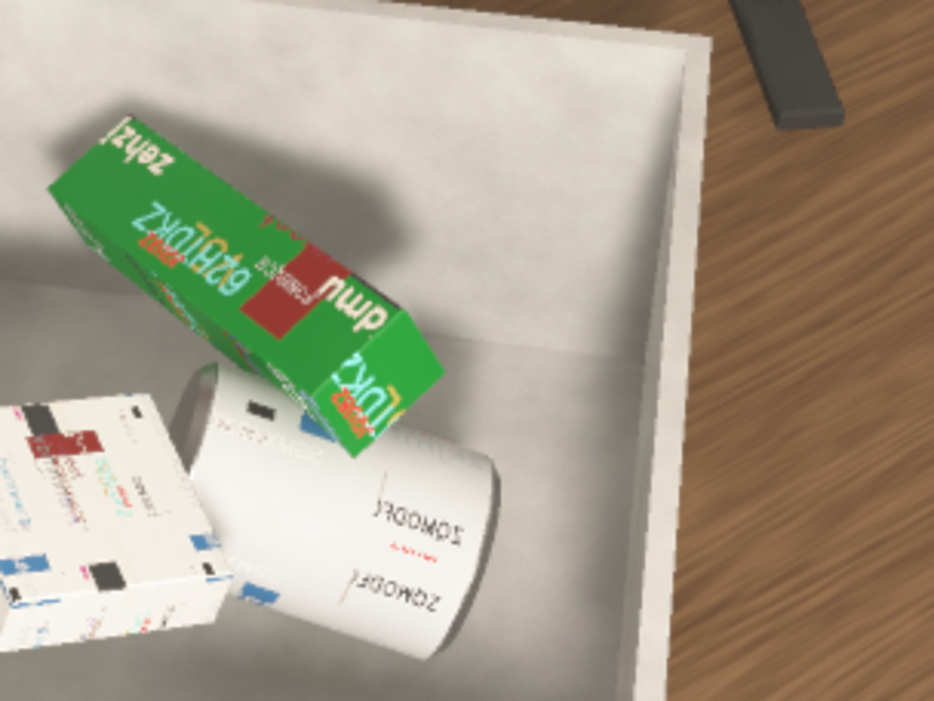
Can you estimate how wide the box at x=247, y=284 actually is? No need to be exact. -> 2 inches
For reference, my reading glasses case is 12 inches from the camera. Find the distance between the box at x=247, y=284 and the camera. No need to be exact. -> 40 inches
